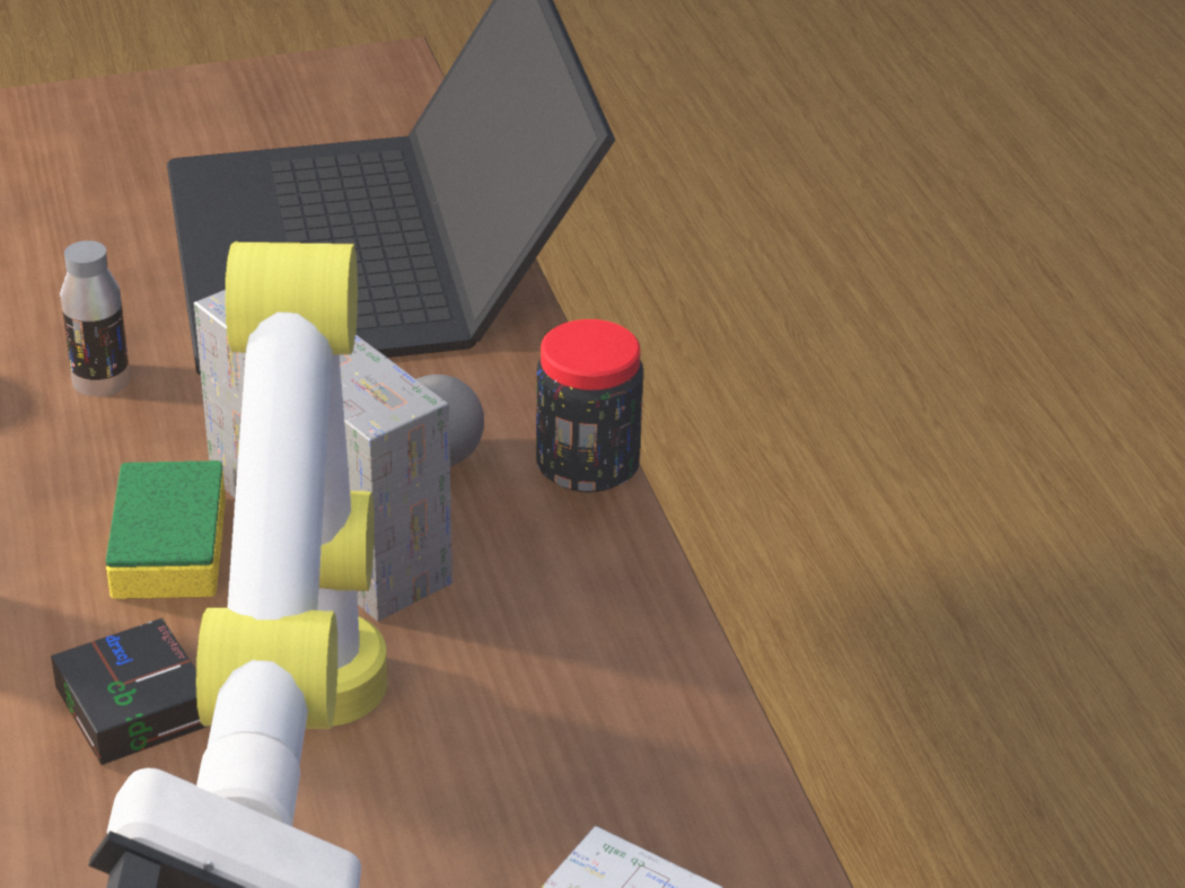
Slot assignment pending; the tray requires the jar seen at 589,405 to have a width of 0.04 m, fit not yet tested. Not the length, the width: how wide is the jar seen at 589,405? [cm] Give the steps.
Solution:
Distance from the camera ~ 164.1 cm
Edges: (536, 403), (641, 407)
Apparent size = sqrt((641 - 536)**2 + (407 - 403)**2) = 105 px
Focal length ~ 2380 px
Real size = distance from the camera * apparent size / focal length = 164.1 * 105 / 2380 = 7.2 cm
